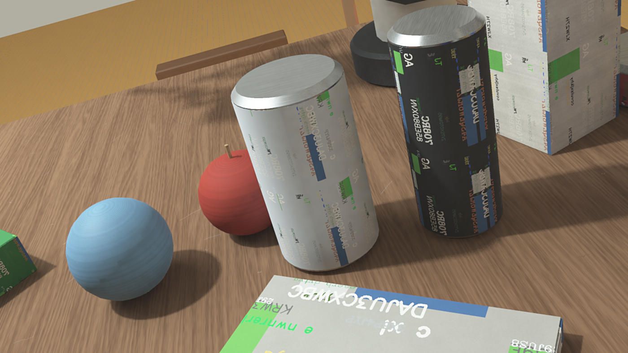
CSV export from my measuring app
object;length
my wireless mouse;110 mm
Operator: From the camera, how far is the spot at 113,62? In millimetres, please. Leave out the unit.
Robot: 3335
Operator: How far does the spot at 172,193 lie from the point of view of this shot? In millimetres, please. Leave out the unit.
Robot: 520
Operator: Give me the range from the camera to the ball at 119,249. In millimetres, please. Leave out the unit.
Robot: 371
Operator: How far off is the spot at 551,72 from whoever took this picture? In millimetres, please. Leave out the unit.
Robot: 406
